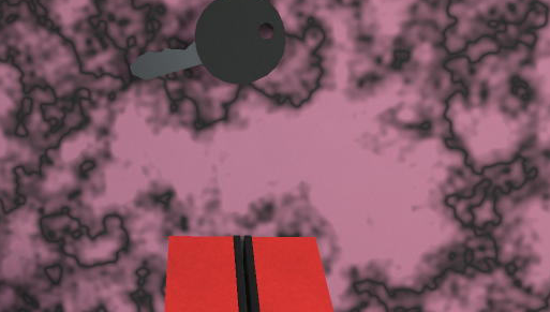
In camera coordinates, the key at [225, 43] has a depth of 15.9 centimeters.
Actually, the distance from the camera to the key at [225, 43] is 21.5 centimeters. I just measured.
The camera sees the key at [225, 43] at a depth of 21.5 centimeters.
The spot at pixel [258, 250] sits 16.9 centimeters from the camera.
